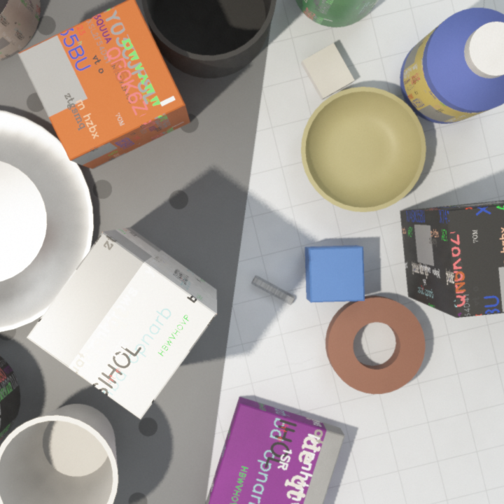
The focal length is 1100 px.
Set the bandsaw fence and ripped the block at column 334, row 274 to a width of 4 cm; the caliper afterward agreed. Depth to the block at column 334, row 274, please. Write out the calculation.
Real size ~ 4.0 cm, as given
Endpoints: (306, 274), (363, 273)
Apparent size = sqrt((363 - 306)**2 + (274 - 273)**2) = 57 px
Depth = focal length * real size / apparent size = 1100 * 4.0 / 57 = 77.2 cm
